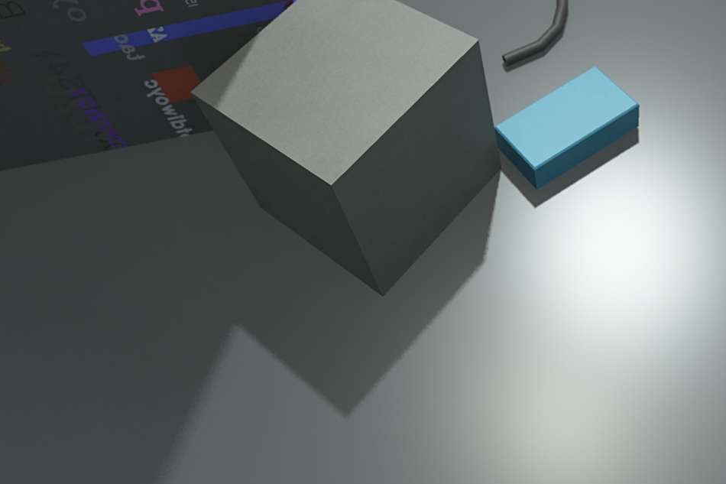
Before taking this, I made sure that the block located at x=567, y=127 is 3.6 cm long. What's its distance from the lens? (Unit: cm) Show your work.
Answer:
Physical size ≈ 3.6 cm (as stated)
Endpoints: (511, 161), (623, 91)
Apparent size = sqrt((623 - 511)^2 + (161 - 91)^2) = 132 px
Focal length ≈ 840 px
Depth = focal length * physical size / apparent size = 840 * 3.6 / 132 = 22.9 cm
